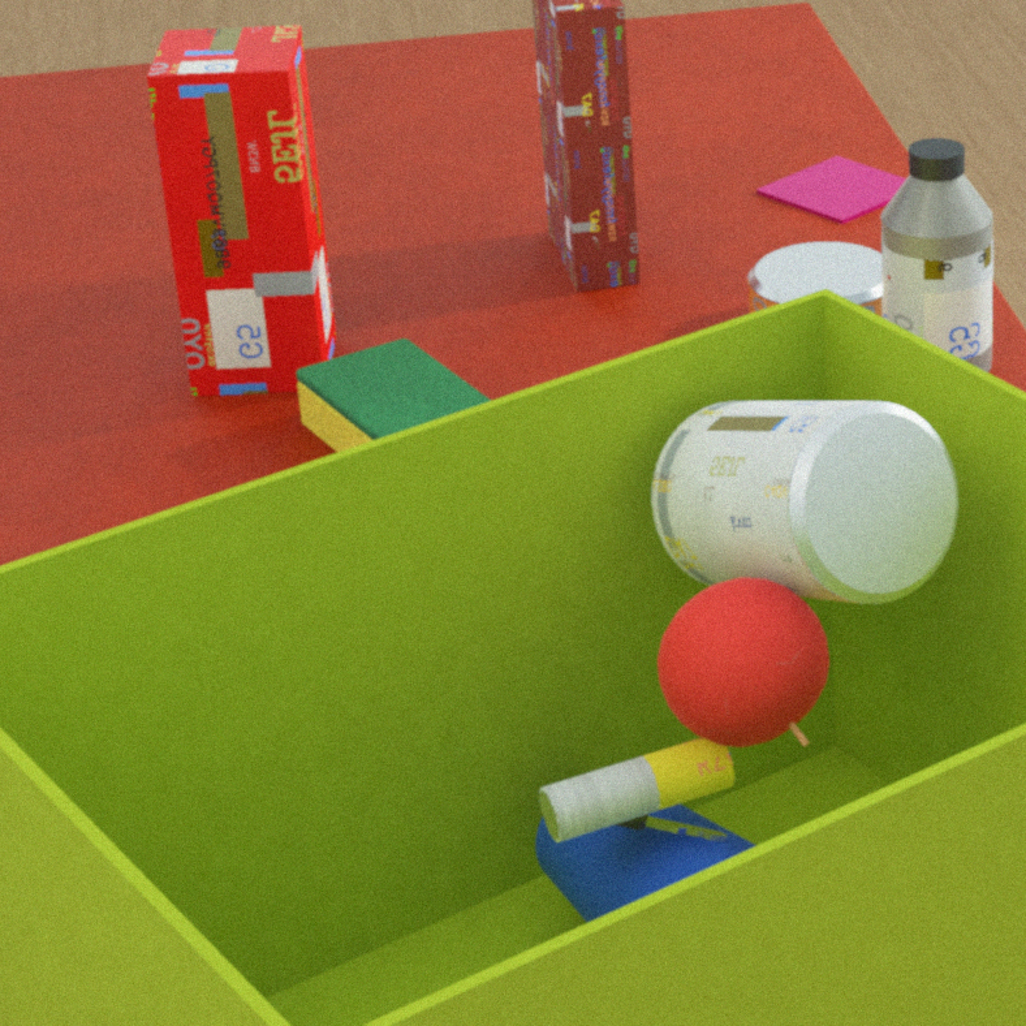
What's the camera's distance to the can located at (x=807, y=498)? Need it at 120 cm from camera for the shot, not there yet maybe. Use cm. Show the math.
Physical span ≈ 7.2 cm
Edge pixels: (804, 401), (804, 596)
Span in pixels = 596 − 401 = 195 px
Focal length ≈ 2950 px
Depth = focal length × physical span / span in pixels = 2950 × 7.2 / 195 = 108.9 cm
